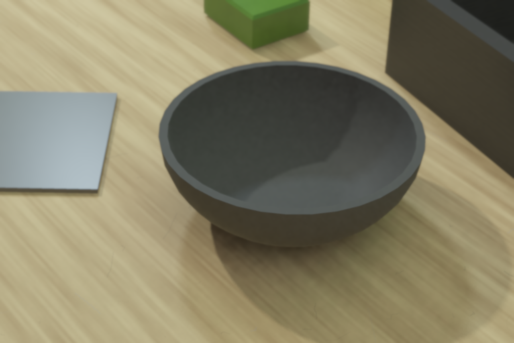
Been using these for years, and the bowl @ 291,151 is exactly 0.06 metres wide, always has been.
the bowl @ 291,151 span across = 0.06 metres
